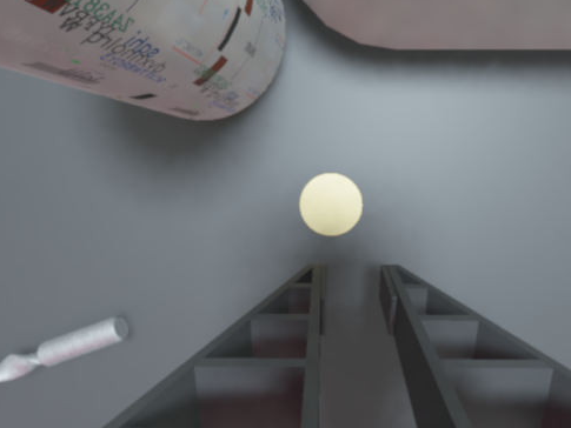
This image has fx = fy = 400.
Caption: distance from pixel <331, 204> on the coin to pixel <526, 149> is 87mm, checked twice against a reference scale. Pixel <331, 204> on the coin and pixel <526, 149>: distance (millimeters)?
87mm
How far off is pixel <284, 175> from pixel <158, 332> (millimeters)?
approximately 101mm
